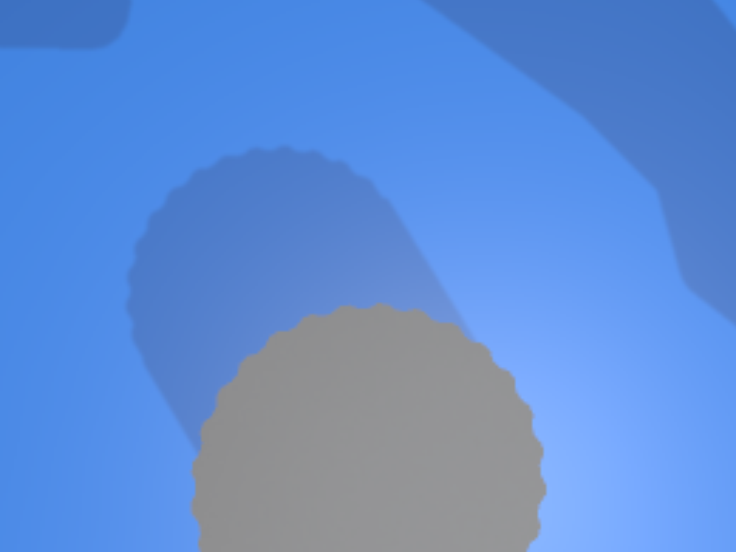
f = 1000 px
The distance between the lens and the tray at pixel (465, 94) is 12.8 cm.
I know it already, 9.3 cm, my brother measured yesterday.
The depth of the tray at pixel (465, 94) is 9.3 cm.
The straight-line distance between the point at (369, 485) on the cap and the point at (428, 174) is 3.2 cm.
